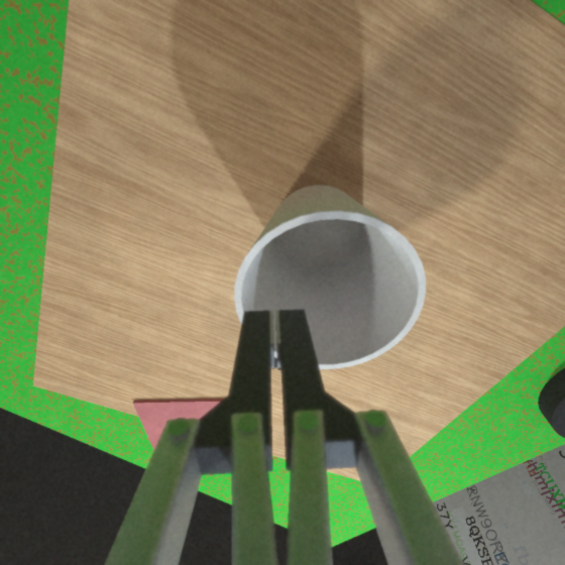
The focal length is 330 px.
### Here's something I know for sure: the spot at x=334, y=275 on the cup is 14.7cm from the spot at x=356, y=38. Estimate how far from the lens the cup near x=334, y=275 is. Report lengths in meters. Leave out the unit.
0.251

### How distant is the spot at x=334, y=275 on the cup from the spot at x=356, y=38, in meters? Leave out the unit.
0.147

